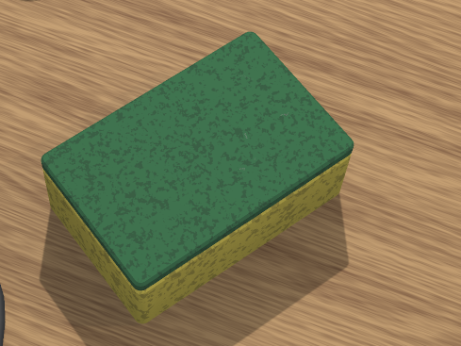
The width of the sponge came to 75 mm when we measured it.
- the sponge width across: 75 mm.
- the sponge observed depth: 418 mm.
